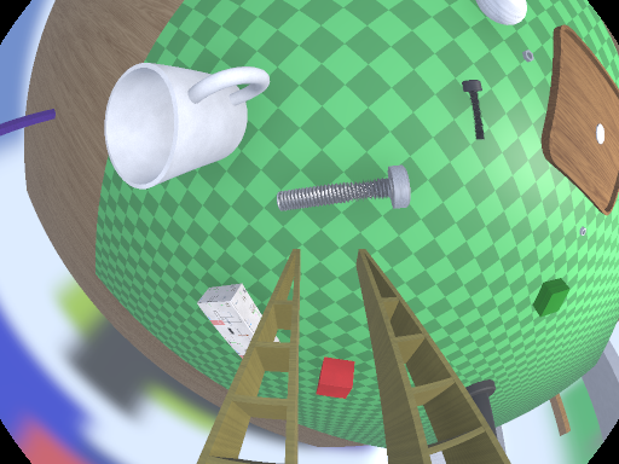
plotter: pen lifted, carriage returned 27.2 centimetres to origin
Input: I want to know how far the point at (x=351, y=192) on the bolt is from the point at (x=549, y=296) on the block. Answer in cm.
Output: 27.9 centimetres
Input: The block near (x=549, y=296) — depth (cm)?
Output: 15 centimetres
